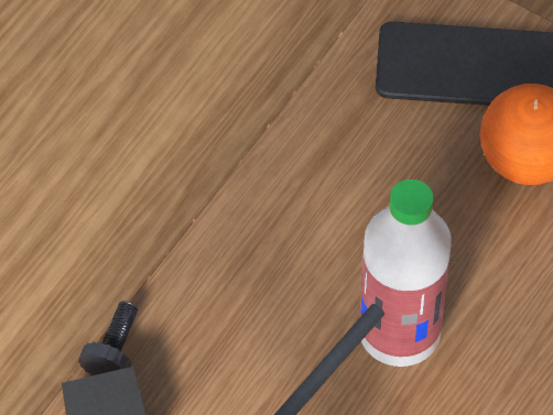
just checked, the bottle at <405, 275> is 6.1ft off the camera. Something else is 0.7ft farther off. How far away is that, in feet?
6.8ft

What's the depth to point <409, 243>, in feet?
6.1ft

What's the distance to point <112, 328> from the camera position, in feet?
6.4ft

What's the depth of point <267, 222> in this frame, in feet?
6.7ft

